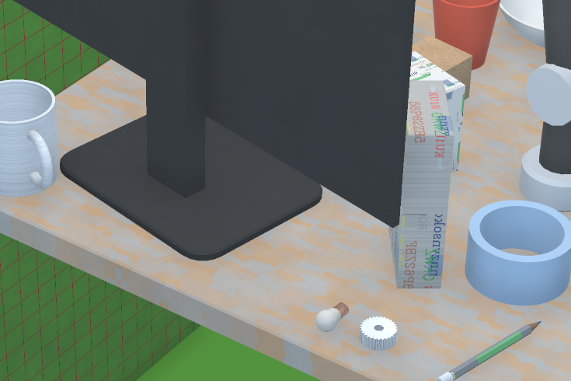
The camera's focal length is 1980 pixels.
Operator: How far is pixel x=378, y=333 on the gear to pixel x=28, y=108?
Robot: 0.44 meters
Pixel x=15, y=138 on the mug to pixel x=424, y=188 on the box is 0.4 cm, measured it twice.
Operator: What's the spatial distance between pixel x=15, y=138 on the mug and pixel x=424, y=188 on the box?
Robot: I think there's been a mix-up: it looks like 0.4 meters, not 0.4 cm.
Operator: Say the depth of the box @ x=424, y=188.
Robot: 1.71 meters
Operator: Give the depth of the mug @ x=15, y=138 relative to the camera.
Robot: 1.84 meters
